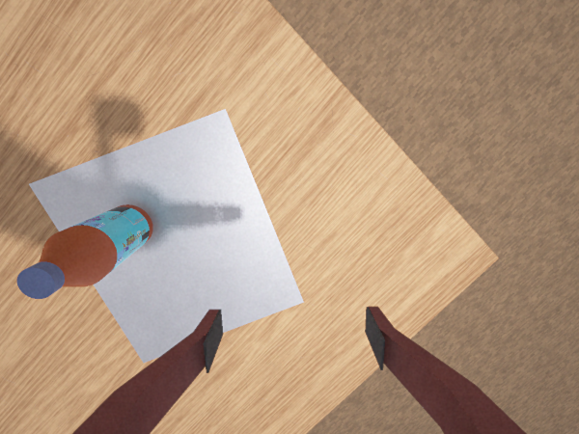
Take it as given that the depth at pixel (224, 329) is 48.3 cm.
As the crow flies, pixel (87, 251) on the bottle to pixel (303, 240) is 28 cm.
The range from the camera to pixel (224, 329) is 48.3 cm.
